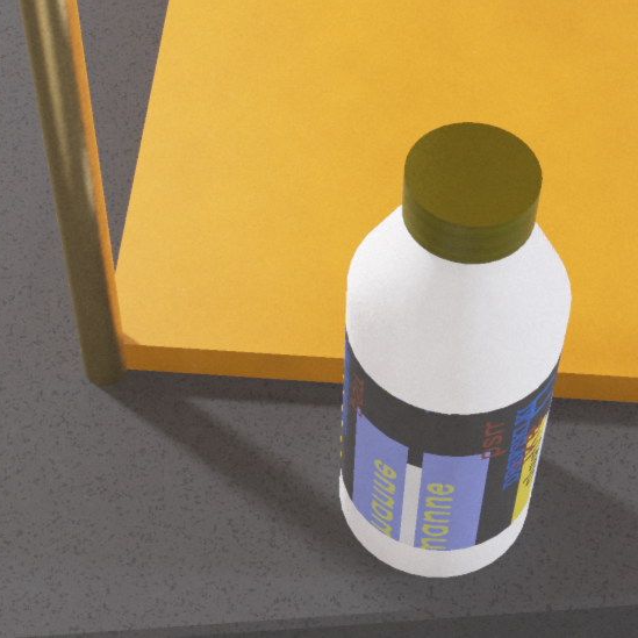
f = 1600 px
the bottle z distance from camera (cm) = 35.8
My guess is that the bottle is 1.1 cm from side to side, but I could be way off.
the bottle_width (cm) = 5
